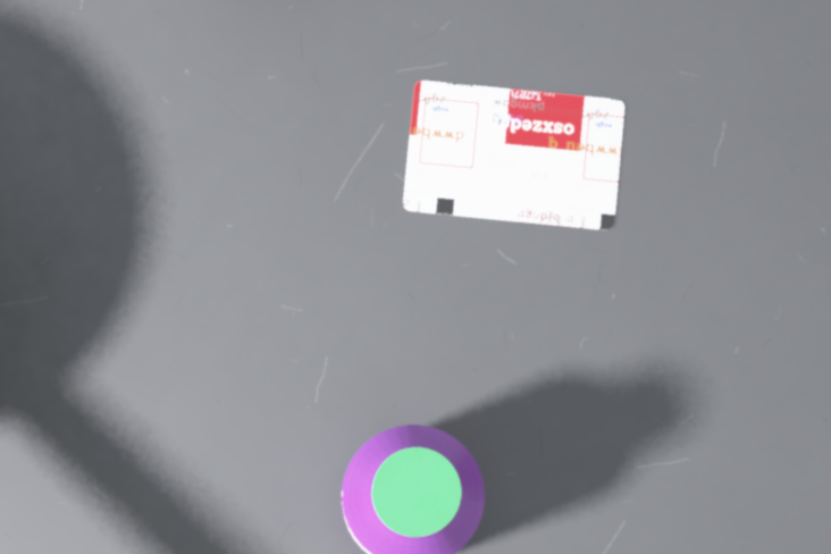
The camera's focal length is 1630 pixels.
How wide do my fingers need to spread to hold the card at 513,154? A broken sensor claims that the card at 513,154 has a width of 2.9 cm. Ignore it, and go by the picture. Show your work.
Distance ≈ 66.6 cm
Edges: (508, 219), (520, 91)
Span in the image = √((520 - 508)² + (219 - 91)²) = 129 px
Actual span = distance × span in the image / focal length = 66.6 × 129 / 1630 = 5.3 cm
